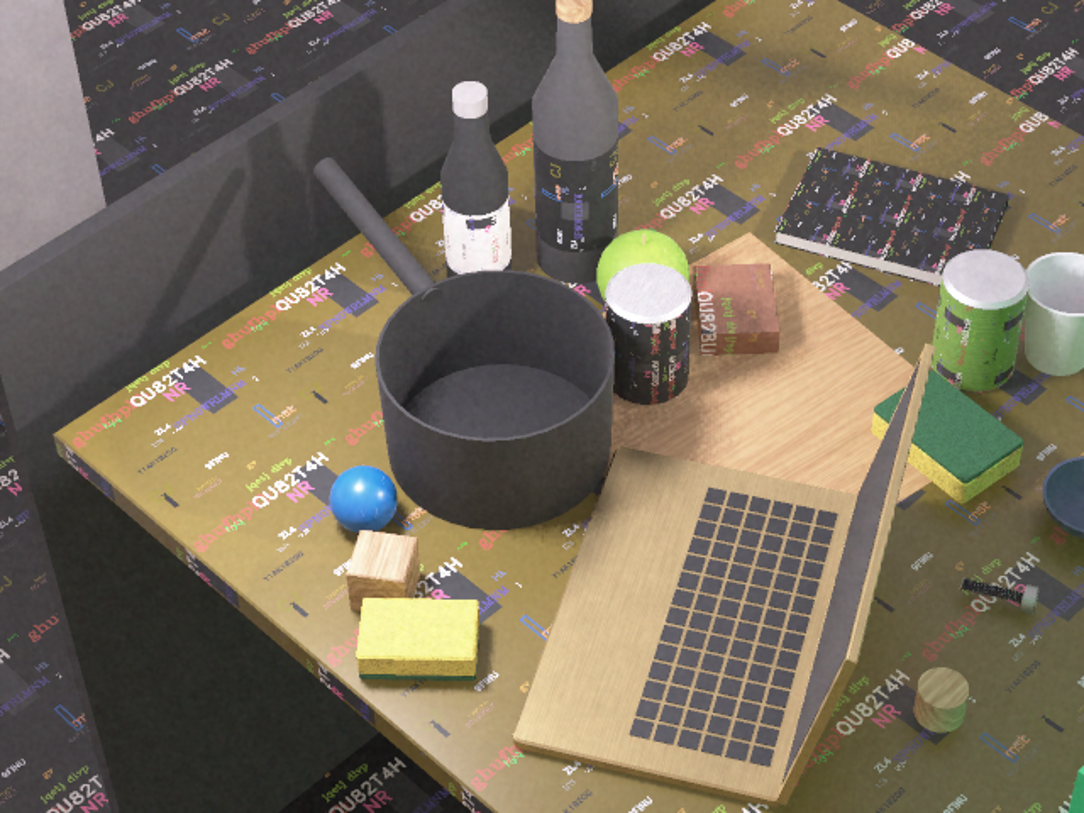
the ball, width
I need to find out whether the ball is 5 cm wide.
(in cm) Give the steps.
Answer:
Depth ≈ 194.1 cm
Edge pixels: (331, 499), (397, 499)
Apparent size = 397 - 331 = 66 px
Focal length ≈ 2340 px
Real size = depth × apparent size / focal length = 194.1 × 66 / 2340 = 5.5 cm
